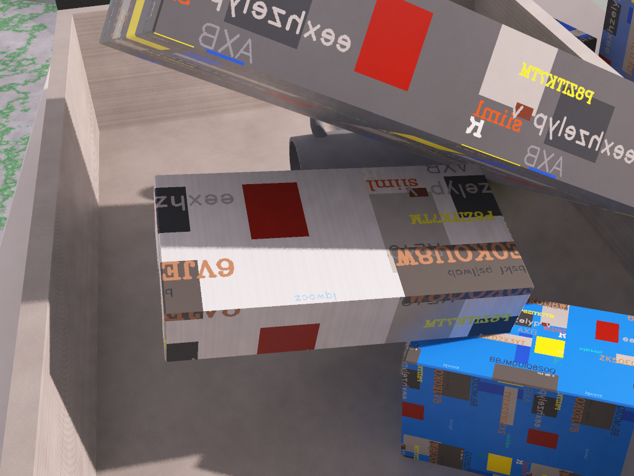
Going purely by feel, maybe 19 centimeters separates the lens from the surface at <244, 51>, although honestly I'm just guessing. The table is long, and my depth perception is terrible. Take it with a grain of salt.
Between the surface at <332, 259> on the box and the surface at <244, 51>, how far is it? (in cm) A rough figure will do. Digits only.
12

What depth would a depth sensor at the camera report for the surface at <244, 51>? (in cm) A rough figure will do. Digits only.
32

